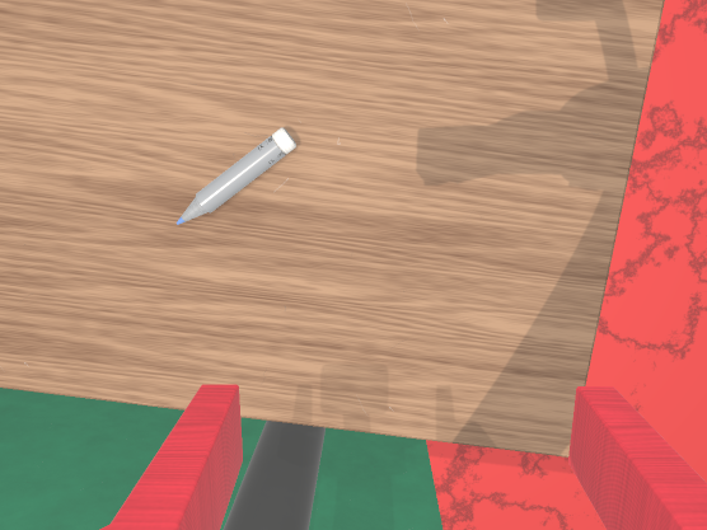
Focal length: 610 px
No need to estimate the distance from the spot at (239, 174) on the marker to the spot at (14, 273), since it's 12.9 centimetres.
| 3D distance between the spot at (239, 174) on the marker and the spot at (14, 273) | 12.9 centimetres |
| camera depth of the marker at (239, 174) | 28.4 centimetres |
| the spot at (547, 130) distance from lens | 28.7 centimetres |
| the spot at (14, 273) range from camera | 30.7 centimetres |
